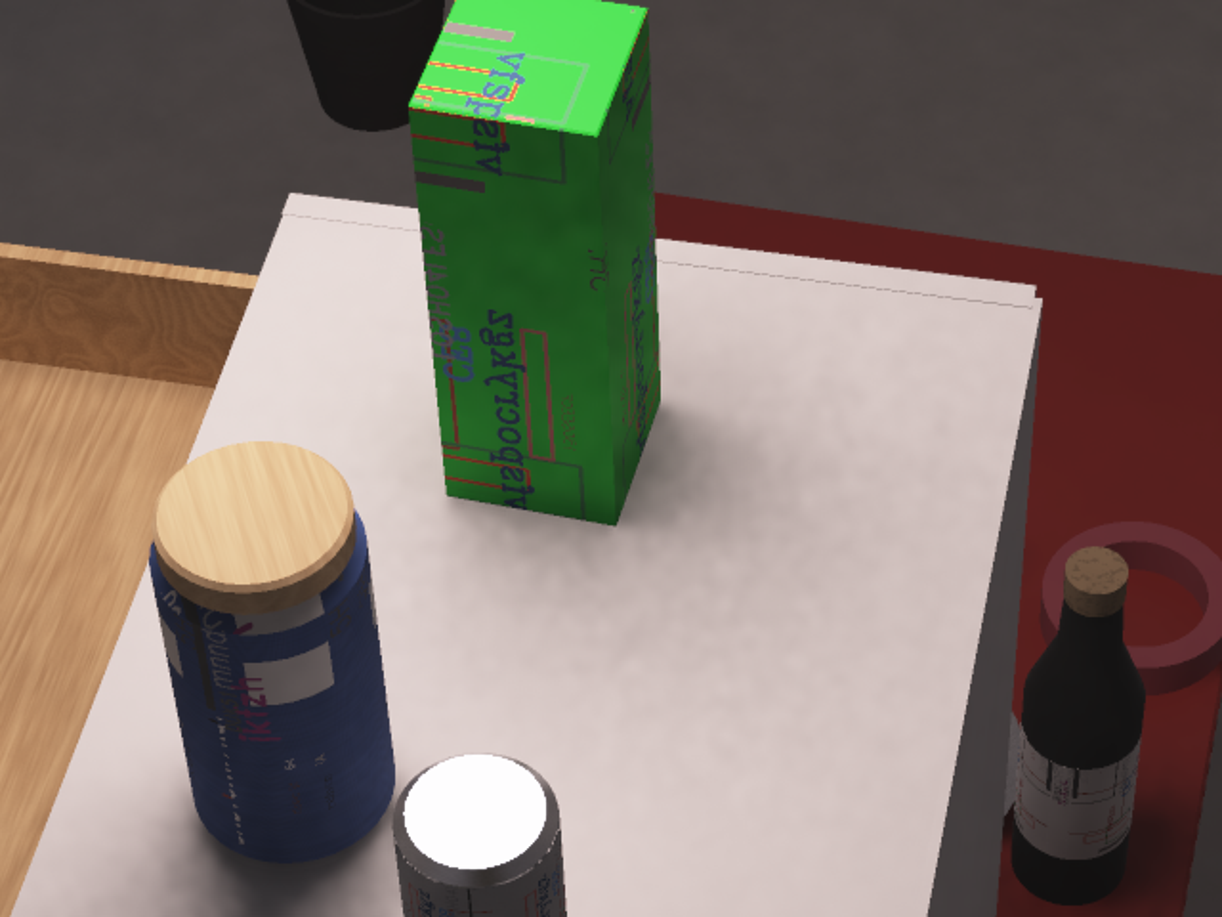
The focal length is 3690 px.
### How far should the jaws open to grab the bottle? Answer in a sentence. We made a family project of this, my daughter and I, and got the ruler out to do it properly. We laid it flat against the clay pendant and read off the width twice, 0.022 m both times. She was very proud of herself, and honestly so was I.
Width-wise, the bottle comes in at 0.06 m.

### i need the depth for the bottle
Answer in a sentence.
The bottle is at a depth of 1.81 m.

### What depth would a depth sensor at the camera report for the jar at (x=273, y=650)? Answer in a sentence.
The camera sees the jar at (x=273, y=650) at a depth of 1.23 m.

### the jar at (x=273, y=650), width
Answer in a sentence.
The span of the jar at (x=273, y=650) from edge to edge is 0.07 m.

